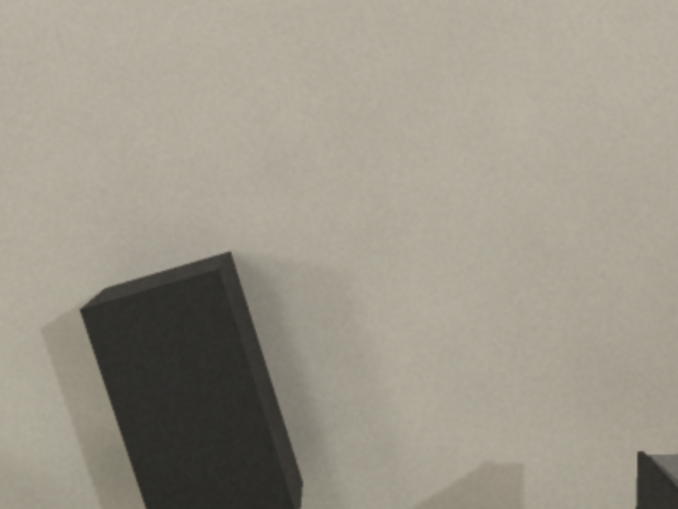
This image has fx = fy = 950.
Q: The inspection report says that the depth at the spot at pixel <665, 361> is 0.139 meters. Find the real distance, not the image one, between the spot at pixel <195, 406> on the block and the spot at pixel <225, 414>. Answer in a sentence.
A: A string stretched from the spot at pixel <195, 406> on the block to the spot at pixel <225, 414> would measure 0.004 meters.
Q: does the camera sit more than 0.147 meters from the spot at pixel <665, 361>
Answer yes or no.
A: No.
